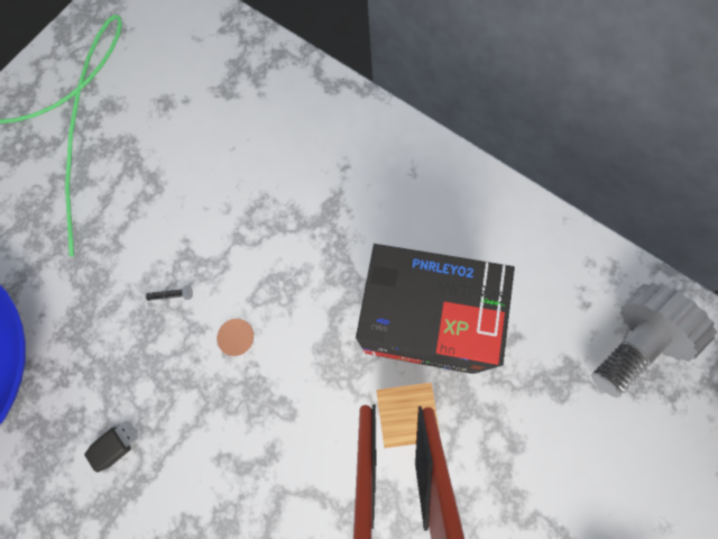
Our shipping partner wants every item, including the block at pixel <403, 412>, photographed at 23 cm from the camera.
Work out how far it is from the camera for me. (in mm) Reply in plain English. That's 283 millimetres.
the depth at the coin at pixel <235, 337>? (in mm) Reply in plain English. Maybe 332 millimetres.
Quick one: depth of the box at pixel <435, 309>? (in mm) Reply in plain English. Approximately 238 millimetres.
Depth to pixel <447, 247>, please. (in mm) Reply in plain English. It's roughly 340 millimetres from the lens.
